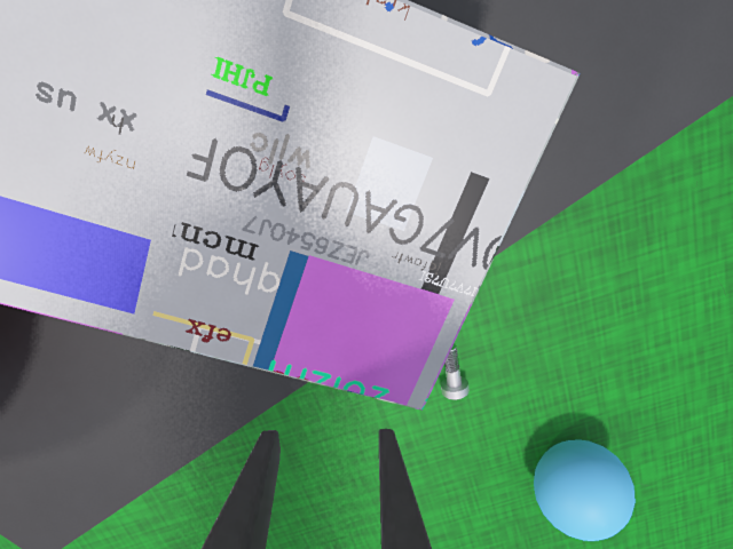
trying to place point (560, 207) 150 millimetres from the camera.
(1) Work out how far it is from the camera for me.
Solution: 195 millimetres.
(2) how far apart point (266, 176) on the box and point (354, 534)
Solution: Close to 205 millimetres.
